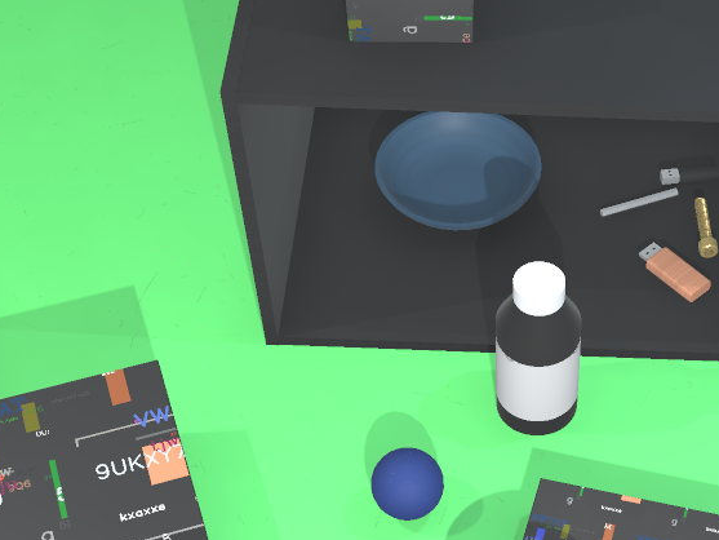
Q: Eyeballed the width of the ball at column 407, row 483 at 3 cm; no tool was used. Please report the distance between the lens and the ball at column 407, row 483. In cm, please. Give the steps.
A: True size ≈ 4.2 cm
Opposite edges: (371, 483), (443, 483)
Size in pixels = 443 − 371 = 72 px
Focal length ≈ 1710 px
Distance from the camera = focal length × true size ÷ size in pixels = 1710 × 4.2 ÷ 72 = 99.8 cm
